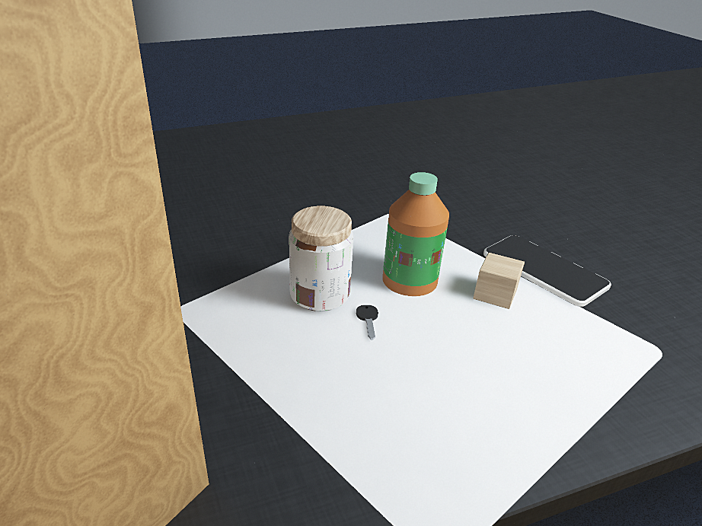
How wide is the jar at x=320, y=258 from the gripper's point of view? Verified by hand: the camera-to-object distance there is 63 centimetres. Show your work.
Depth ≈ 63.0 cm (given)
Edges: (289, 258), (351, 258)
Span in pixels = 351 − 289 = 62 px
Focal length ≈ 570 px
Actual span = depth × span in pixels / focal length = 63.0 × 62 / 570 = 6.9 cm
